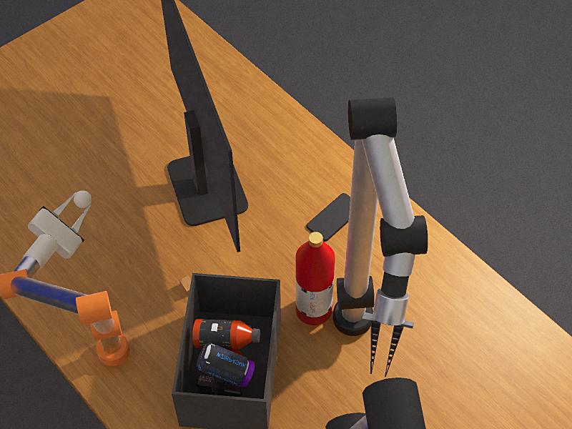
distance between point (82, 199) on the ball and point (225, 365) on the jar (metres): 0.59
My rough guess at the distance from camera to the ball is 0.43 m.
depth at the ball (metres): 2.44
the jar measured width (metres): 0.06
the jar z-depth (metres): 2.14
